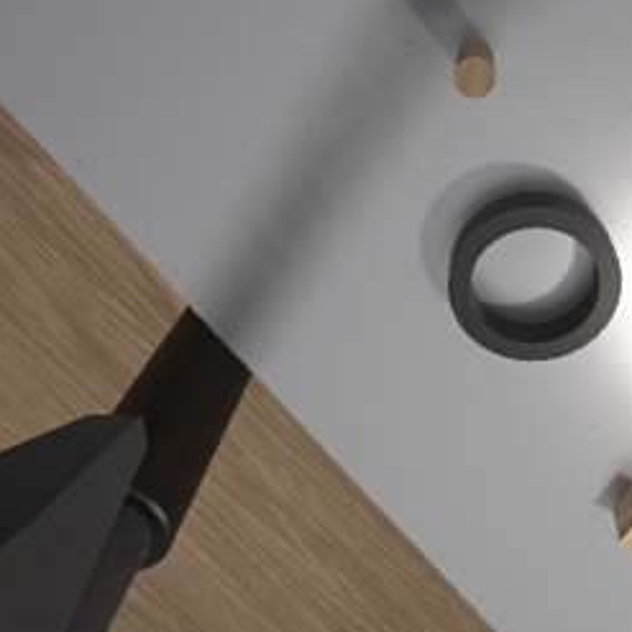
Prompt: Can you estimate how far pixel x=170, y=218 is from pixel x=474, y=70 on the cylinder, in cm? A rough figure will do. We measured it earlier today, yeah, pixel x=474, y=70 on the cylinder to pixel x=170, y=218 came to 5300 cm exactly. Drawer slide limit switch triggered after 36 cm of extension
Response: I think there's been a mix-up: it looks like 21 cm, not 5300 cm.

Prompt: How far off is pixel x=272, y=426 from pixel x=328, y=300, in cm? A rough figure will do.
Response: 113 cm

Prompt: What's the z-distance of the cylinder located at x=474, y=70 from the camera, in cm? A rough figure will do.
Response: 35 cm

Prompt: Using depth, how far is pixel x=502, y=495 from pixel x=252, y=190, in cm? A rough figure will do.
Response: 28 cm

